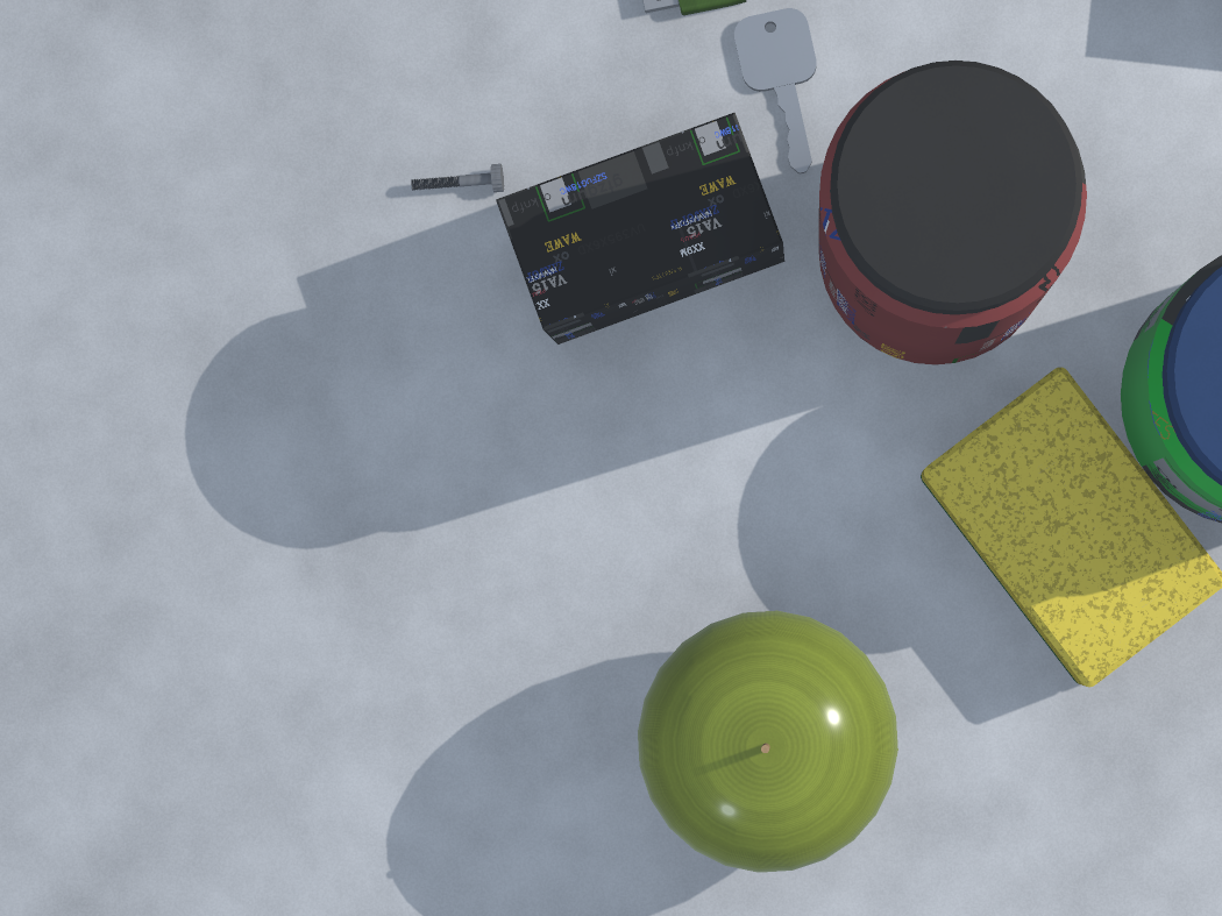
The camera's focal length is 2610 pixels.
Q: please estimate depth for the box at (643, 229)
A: Approximately 33.1 inches.
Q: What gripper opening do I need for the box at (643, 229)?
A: Approximately 2.1 inches.
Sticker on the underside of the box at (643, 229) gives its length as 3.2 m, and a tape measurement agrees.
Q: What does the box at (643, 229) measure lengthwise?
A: Roughly 3.2 inches. The 3.2 m figure must have the wrong number or unit.
